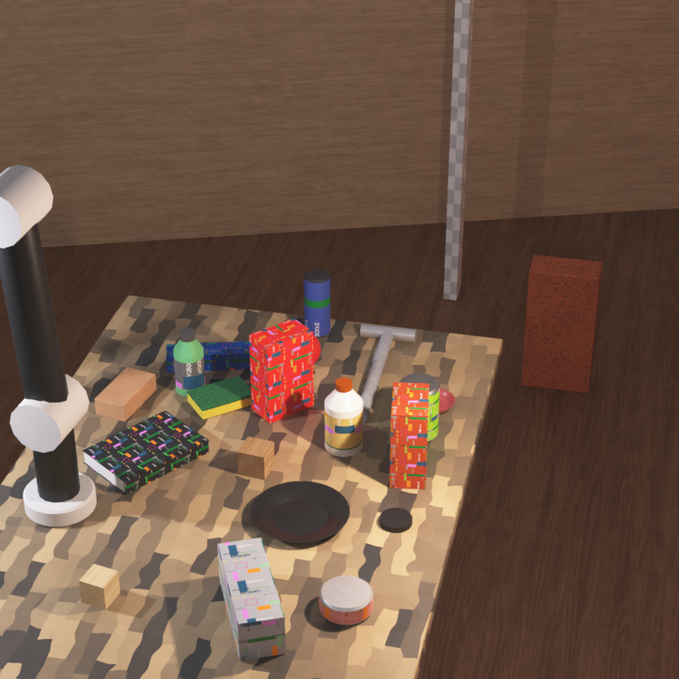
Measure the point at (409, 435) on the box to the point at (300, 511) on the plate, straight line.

About 0.23 m.

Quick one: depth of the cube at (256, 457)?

About 2.78 m.

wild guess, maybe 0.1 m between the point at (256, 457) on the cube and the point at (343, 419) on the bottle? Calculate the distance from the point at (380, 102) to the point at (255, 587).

About 3.07 m.

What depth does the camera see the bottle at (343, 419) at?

About 2.81 m.

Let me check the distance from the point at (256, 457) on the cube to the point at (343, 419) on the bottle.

About 0.17 m.

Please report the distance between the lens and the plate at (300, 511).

About 2.72 m.

